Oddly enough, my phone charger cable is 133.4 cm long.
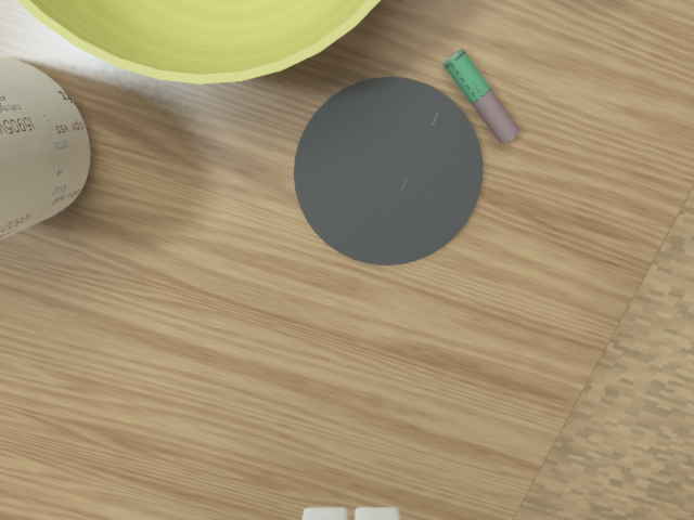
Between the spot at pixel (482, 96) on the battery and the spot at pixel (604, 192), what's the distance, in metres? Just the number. 0.077
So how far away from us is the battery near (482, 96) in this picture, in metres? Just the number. 0.235
